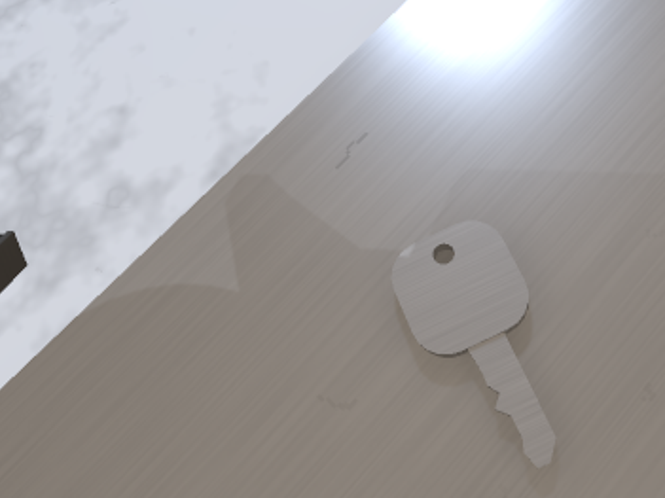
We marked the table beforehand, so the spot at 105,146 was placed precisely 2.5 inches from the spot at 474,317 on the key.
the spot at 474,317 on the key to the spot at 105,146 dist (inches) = 2.5
